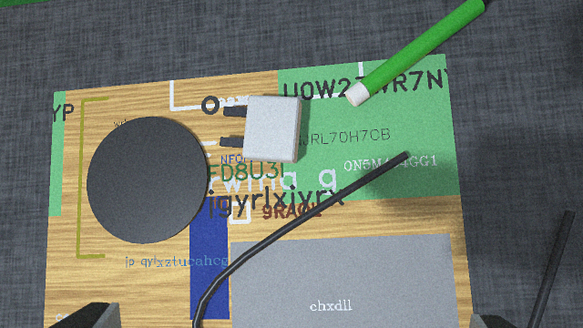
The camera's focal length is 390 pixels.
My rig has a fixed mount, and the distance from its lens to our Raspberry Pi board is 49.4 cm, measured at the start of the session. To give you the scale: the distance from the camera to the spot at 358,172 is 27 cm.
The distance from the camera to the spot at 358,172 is 27 cm.
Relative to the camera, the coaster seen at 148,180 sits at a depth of 28.6 cm.
